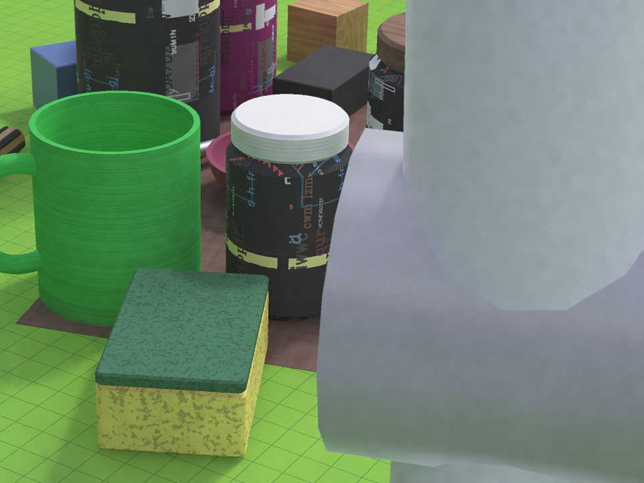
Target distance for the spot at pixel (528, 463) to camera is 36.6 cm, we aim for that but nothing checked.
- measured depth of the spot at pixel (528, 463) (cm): 40.3
